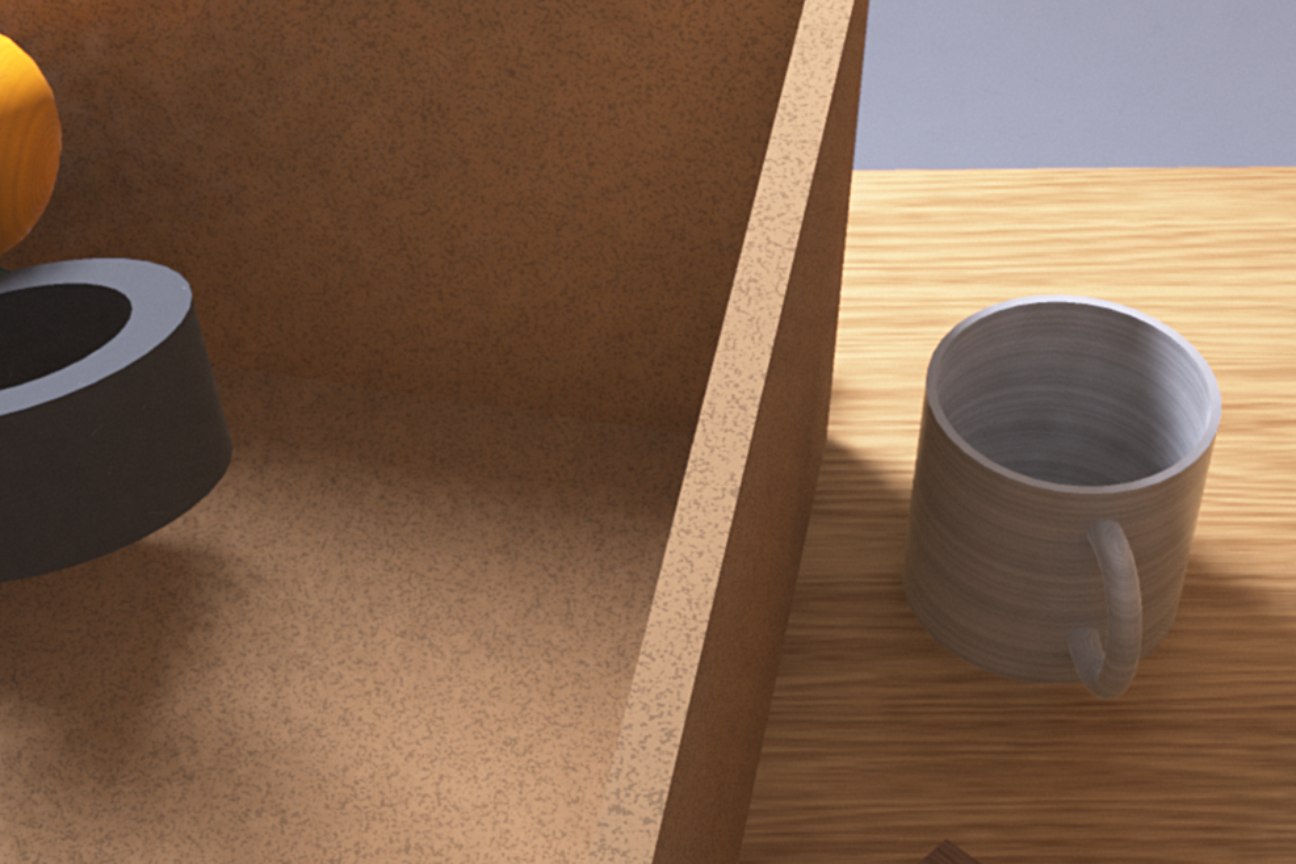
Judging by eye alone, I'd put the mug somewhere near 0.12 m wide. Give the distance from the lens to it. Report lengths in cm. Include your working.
True span: about 8.7 cm
Edge pixels: (915, 457), (1197, 521)
Span in the image = sqrt((1197 - 915)^2 + (521 - 457)^2) = 289 px
Focal length: about 3010 px
Distance = focal length * true span / span in the image = 3010 * 8.7 / 289 = 90.6 cm
